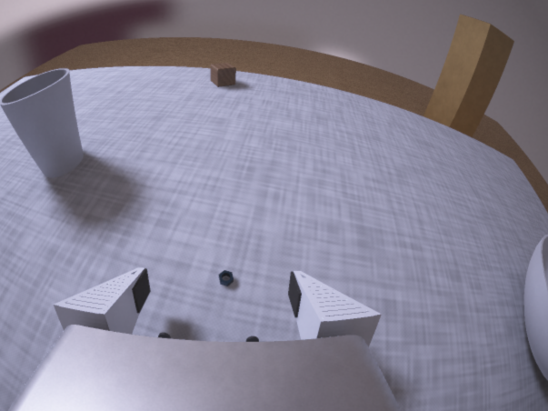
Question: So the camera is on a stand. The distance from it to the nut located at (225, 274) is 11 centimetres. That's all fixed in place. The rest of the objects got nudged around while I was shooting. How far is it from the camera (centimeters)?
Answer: 11 cm.

